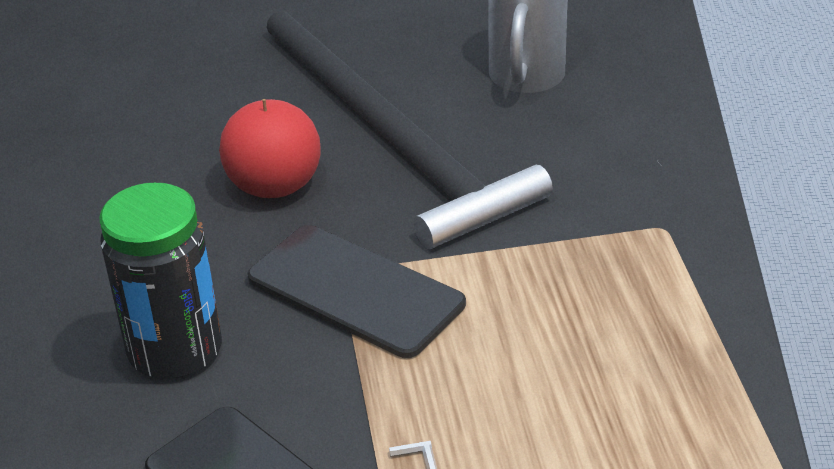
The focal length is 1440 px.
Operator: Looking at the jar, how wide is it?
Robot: 65 mm
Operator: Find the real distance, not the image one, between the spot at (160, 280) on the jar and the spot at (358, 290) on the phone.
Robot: 165 mm
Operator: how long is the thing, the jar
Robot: 134 mm
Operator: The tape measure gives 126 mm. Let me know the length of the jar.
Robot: 126 mm
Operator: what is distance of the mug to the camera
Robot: 1133 mm
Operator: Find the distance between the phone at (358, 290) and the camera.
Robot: 970 mm
